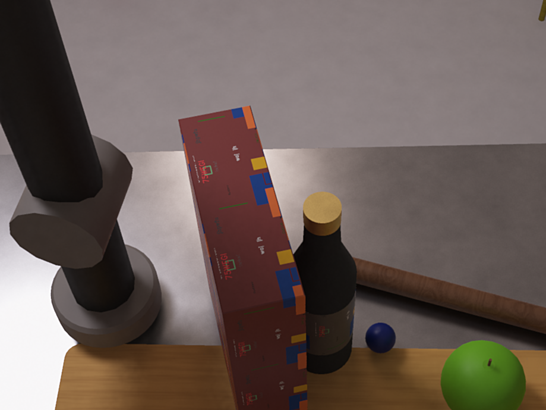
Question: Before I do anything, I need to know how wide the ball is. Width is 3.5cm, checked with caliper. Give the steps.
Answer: Actual size = 3.5 cm (as stated)
Answer: 3.5 cm
